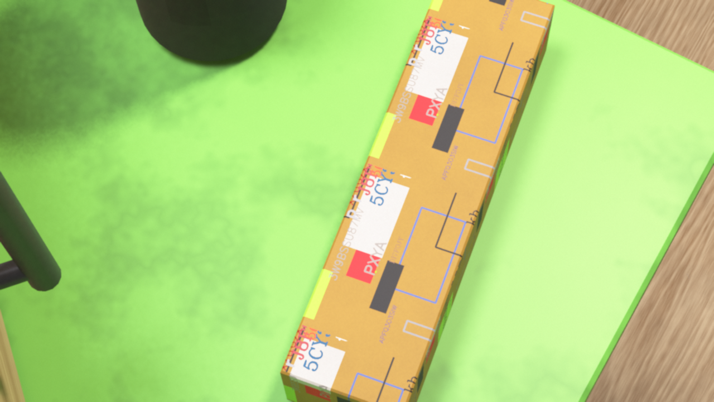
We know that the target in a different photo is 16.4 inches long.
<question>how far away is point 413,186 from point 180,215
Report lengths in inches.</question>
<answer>3.9 inches</answer>
